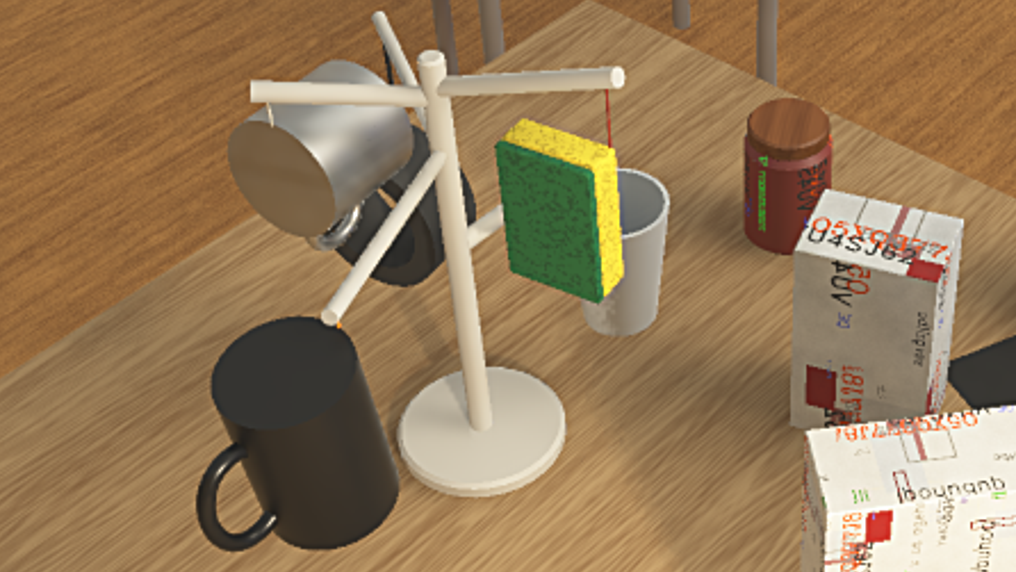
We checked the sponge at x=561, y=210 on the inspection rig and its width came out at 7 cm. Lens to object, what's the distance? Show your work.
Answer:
True size = 7.0 cm (from the question)
Endpoints: (504, 214), (617, 207)
Size in the image = √((617 − 504)² + (214 − 207)²) = 113 px
Focal length ≈ 1810 px
Distance = focal length × true size / size in the image = 1810 × 7.0 / 113 = 112.1 cm
